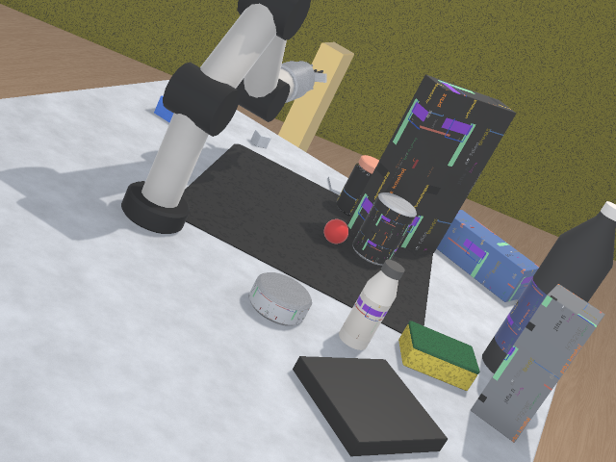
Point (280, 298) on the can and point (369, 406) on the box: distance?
7.9in
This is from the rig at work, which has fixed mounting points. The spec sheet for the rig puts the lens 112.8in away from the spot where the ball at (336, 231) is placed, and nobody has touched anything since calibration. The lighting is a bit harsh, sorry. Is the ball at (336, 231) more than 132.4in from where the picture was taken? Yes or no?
No
